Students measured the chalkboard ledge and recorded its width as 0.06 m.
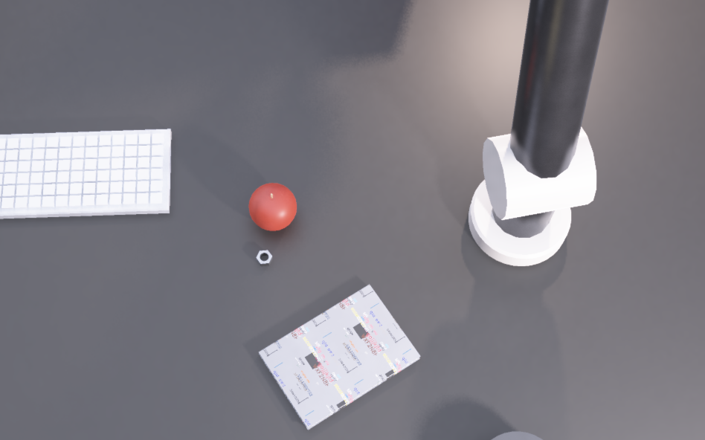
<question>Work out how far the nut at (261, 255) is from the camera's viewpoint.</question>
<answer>1.49 m</answer>
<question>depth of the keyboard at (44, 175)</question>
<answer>1.51 m</answer>
